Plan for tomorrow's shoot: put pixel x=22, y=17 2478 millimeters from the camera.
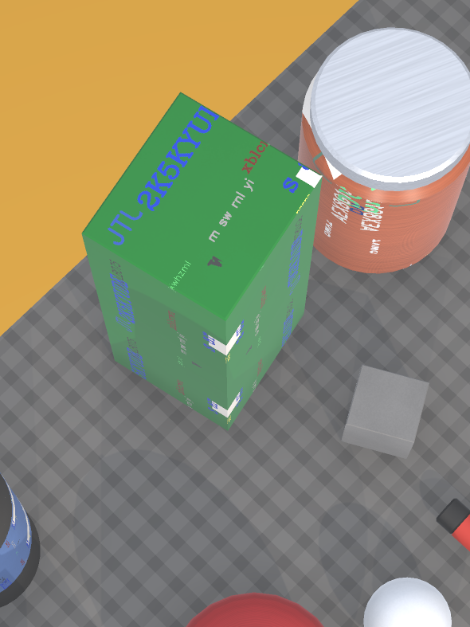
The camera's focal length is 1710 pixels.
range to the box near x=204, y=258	699 millimeters
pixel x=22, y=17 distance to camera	1796 millimeters
